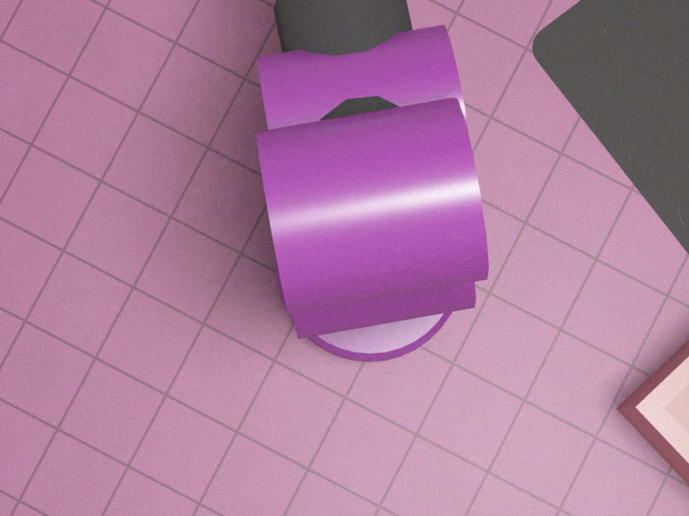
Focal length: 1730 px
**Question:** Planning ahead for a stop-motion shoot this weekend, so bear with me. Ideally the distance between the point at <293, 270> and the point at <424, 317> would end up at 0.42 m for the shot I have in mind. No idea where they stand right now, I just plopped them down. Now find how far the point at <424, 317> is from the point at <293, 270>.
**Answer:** Approximately 0.278 m

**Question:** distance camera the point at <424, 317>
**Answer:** Approximately 1.041 m

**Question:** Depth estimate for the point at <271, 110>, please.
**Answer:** Approximately 0.828 m

